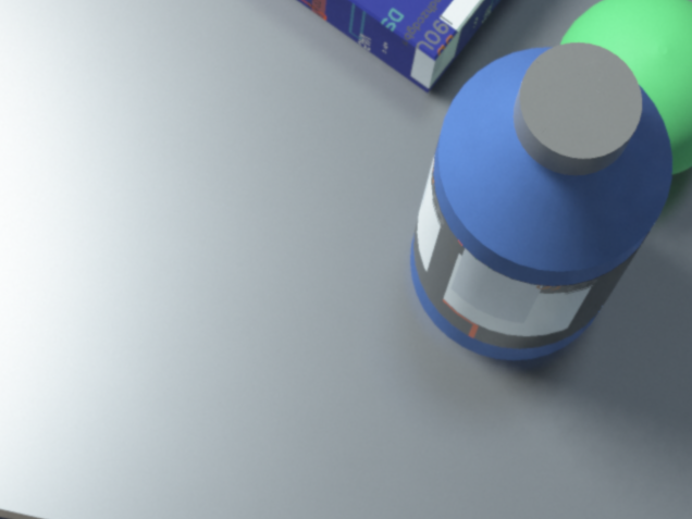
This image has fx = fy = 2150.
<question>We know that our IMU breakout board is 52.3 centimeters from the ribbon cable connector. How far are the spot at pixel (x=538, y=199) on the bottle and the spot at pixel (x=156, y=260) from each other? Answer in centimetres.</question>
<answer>15.5 centimeters.</answer>
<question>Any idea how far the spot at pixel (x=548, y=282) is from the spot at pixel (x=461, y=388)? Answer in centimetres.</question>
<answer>9 centimeters.</answer>
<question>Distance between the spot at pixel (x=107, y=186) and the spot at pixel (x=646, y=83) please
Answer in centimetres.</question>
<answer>16.7 centimeters.</answer>
